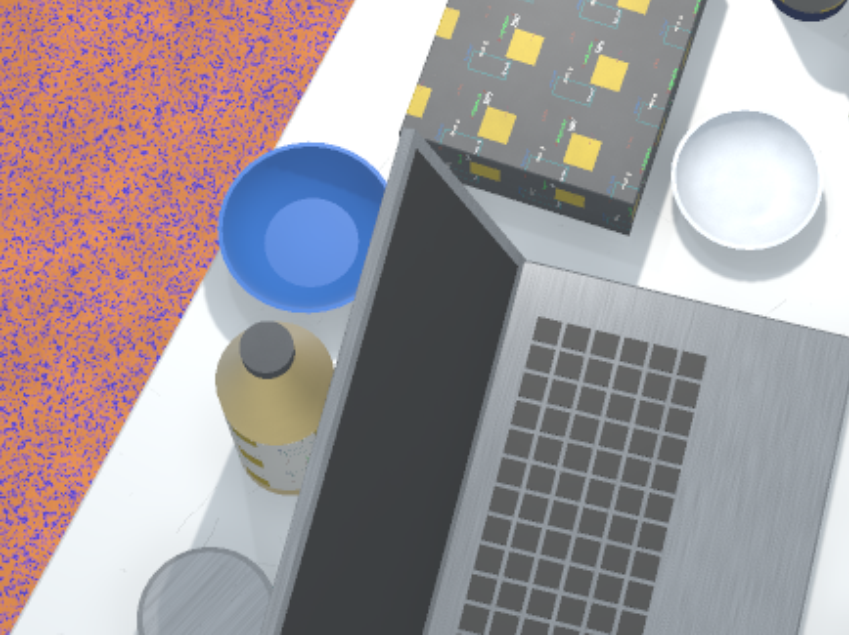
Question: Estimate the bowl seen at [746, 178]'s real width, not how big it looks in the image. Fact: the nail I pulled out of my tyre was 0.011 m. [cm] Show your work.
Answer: Distance from the camera ≈ 173.8 cm
Opposite edges: (694, 125), (799, 230)
Span in the image = √((799 − 694)² + (230 − 125)²) = 148 px
Focal length ≈ 2660 px
Actual span = distance from the camera × span in the image ÷ focal length = 173.8 × 148 ÷ 2660 = 9.7 cm
